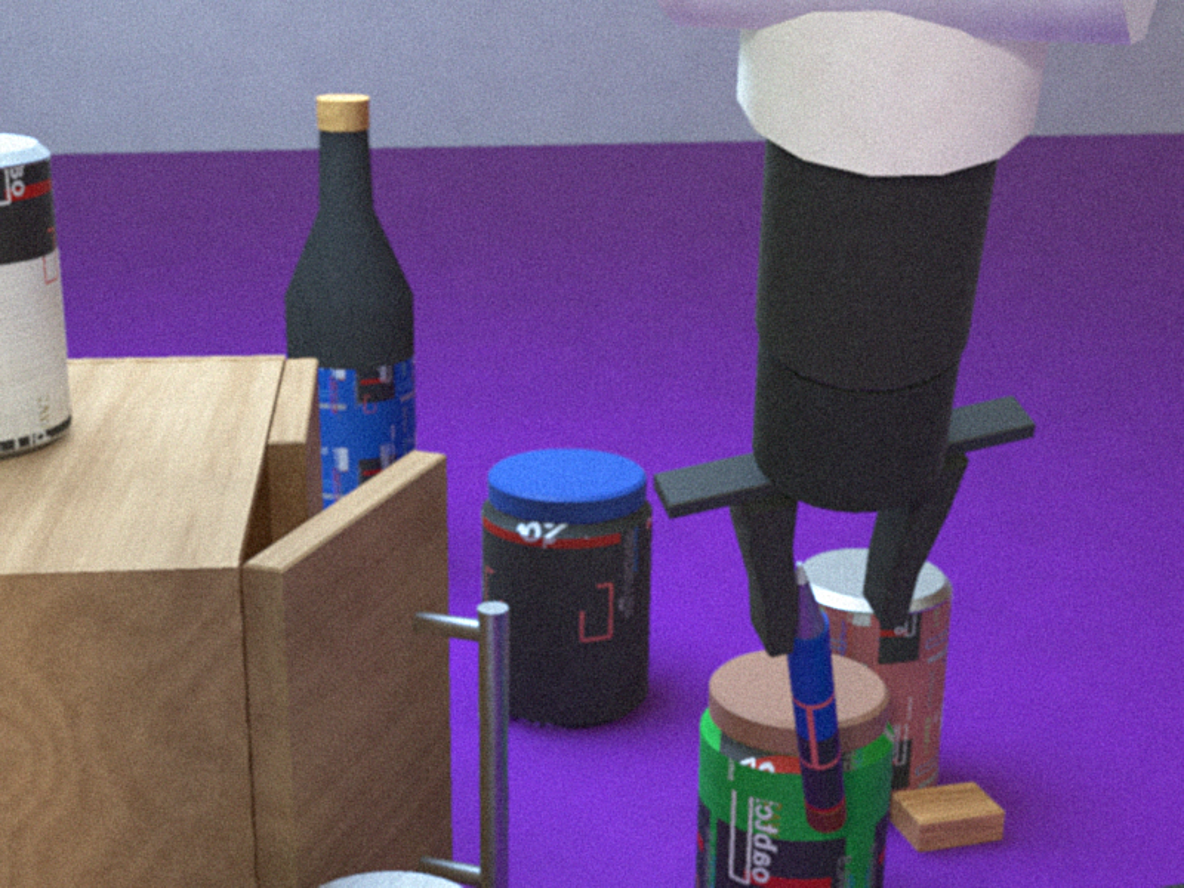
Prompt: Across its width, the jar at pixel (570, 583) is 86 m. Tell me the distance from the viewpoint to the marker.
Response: Maybe 560 mm.

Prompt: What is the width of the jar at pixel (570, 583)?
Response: That 86 m doesn't fit this picture. I'd estimate 86 mm.

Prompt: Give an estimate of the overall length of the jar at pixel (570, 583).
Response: Approximately 147 mm.

